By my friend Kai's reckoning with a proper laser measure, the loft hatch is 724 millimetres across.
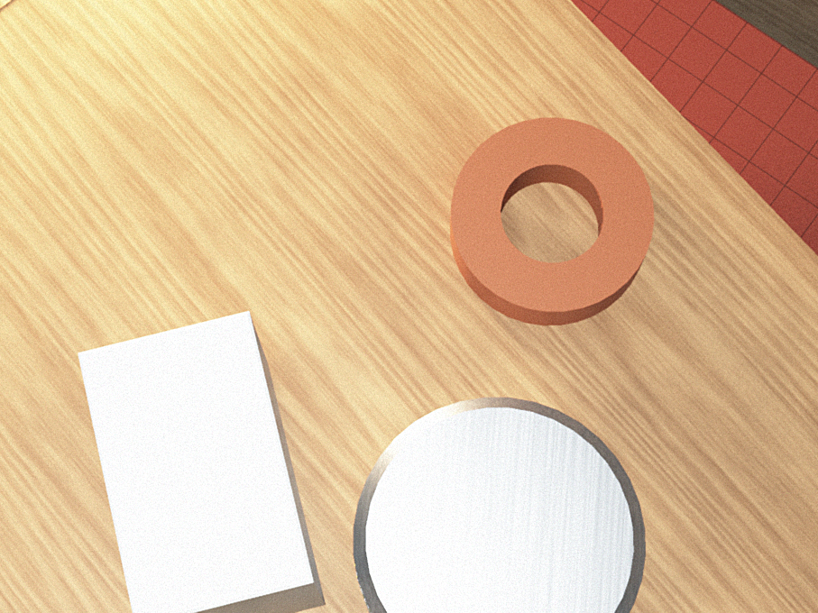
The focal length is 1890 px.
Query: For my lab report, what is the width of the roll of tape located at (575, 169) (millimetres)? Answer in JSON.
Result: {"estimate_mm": 63}
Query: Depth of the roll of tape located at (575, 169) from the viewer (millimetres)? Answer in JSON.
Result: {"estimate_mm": 591}
